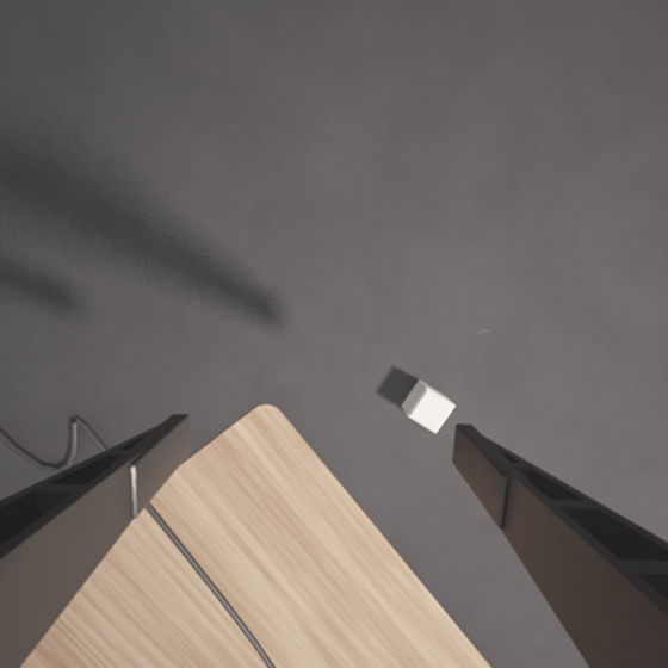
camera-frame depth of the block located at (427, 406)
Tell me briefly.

Approximately 18.9 cm.

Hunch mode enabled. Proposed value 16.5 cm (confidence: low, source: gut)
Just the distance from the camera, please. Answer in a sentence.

Its depth is about 18.9 cm.

